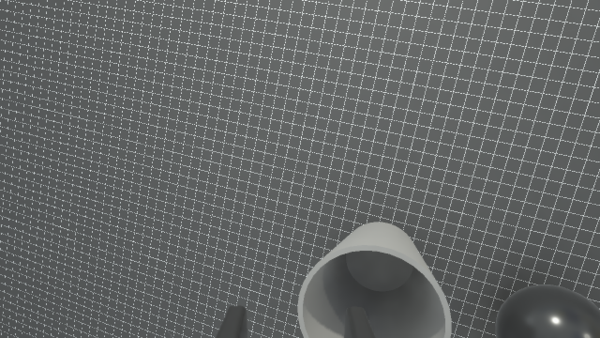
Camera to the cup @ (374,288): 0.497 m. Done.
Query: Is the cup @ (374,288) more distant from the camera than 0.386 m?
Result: Yes.
